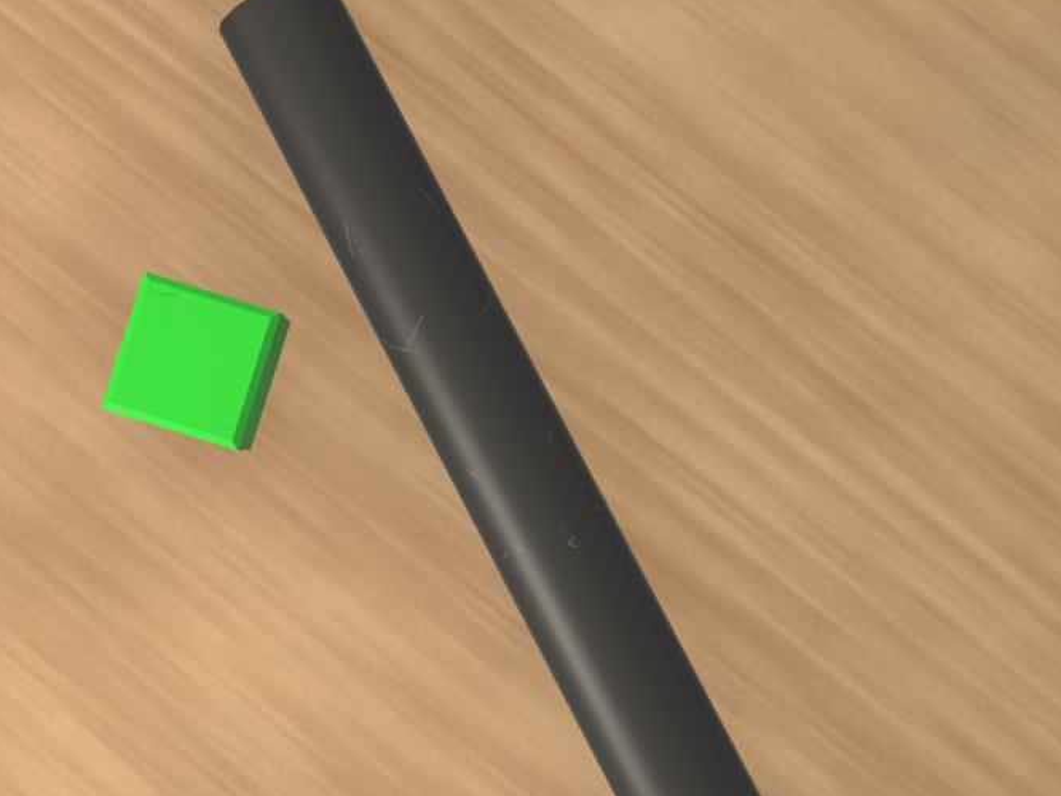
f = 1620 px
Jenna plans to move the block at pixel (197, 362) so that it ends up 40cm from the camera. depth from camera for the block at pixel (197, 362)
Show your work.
Real size ≈ 2.9 cm
Edges: (124, 339), (270, 385)
Size in pixels = √((270 − 124)² + (385 − 339)²) = 153 px
Depth = focal length × real size ÷ size in pixels = 1620 × 2.9 ÷ 153 = 30.7 cm
